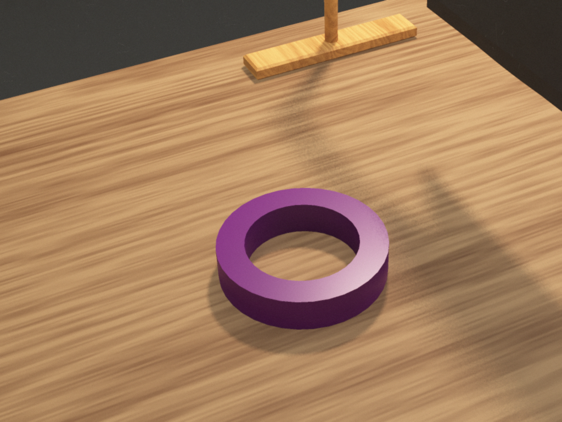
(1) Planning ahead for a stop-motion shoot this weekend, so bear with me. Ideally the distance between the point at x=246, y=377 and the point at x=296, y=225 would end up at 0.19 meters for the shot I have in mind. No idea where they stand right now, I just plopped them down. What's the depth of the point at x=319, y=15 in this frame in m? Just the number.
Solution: 2.77
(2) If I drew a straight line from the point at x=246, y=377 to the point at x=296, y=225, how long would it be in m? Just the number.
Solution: 0.14
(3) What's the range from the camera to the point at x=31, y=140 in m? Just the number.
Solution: 0.77
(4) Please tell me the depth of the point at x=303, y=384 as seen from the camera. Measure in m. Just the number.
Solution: 0.56
